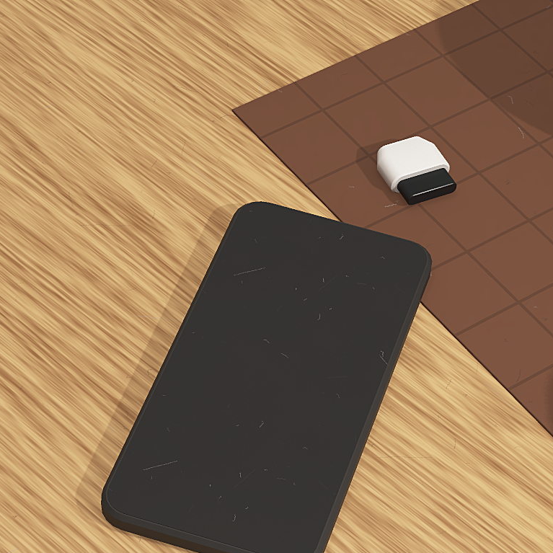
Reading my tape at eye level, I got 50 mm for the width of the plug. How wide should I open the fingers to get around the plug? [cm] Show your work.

True size ≈ 5.0 cm (given)
No estimate is needed, so the answer is 5.0 cm.
